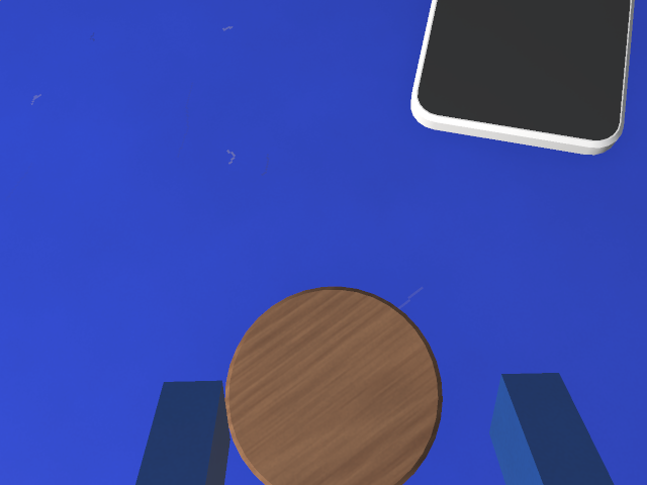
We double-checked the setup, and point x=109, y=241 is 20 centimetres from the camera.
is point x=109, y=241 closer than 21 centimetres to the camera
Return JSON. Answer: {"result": true}
